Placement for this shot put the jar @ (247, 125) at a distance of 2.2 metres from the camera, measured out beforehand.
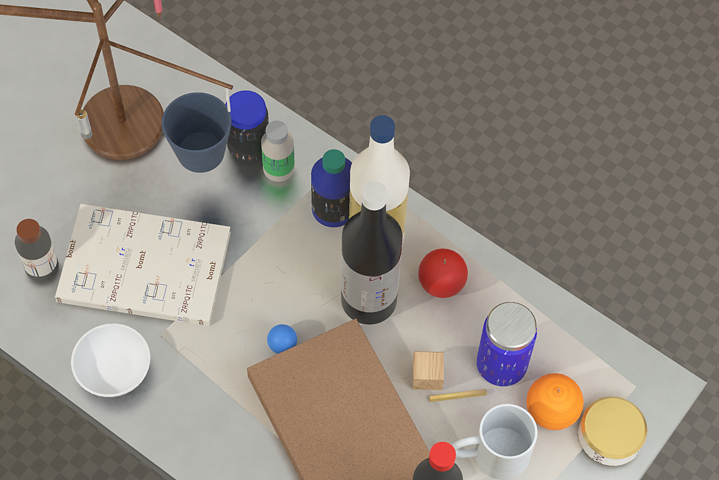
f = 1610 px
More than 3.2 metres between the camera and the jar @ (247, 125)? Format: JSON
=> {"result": false}
